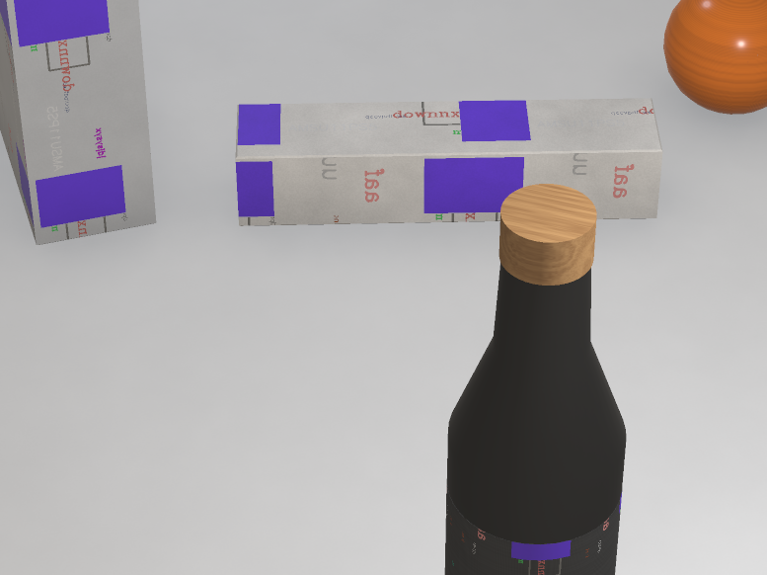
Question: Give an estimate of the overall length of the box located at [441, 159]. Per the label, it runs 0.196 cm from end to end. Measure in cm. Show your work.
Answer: 0.196 cm can't be right, so I'll go by the picture.
Distance from the camera ≈ 107.5 cm
Endpoints: (236, 165), (661, 158)
Span in pixels = sqrt((661 - 236)^2 + (165 - 158)^2) = 425 px
Focal length ≈ 2340 px
True span = distance from the camera * span in pixels / focal length = 107.5 * 425 / 2340 = 19.5 cm
